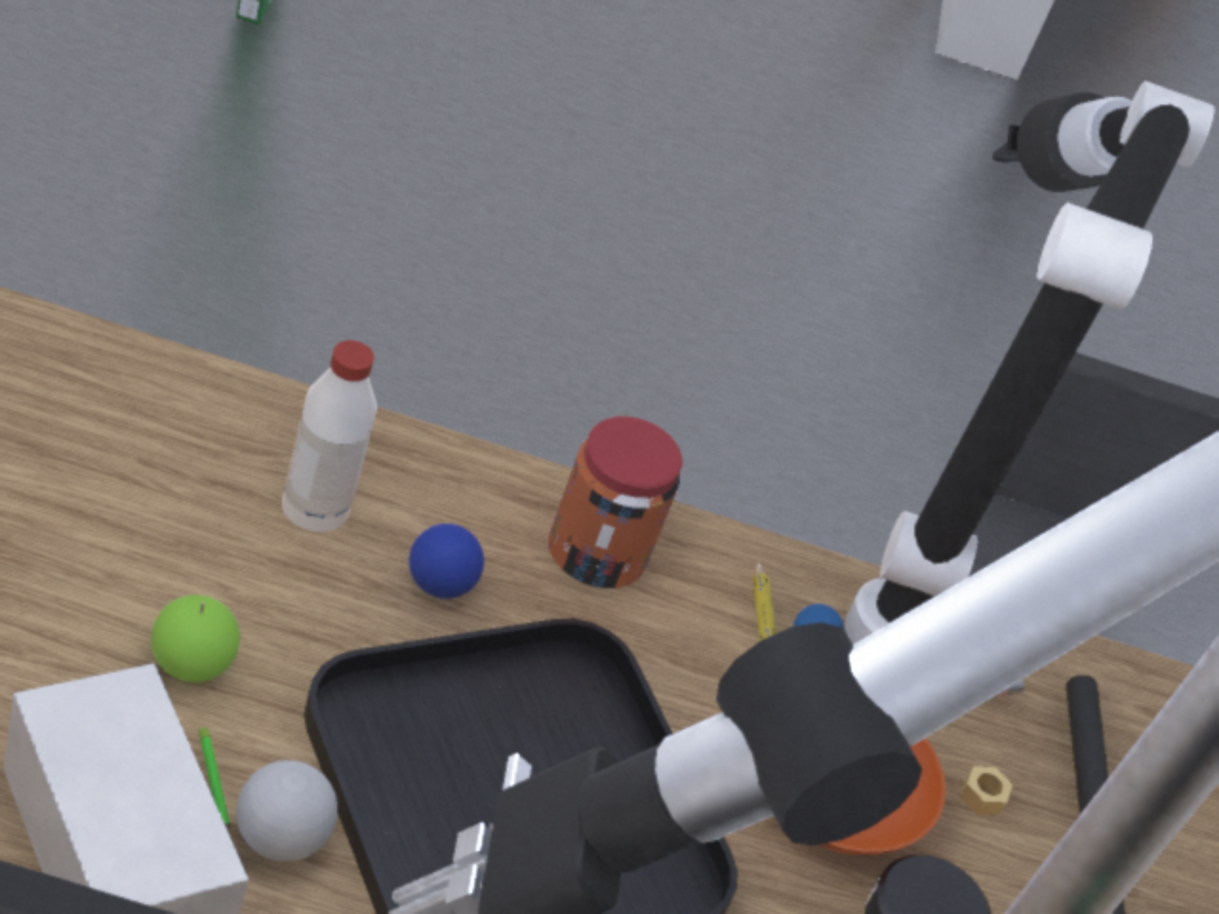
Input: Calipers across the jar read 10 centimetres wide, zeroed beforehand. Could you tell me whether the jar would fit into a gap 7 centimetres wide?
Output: no
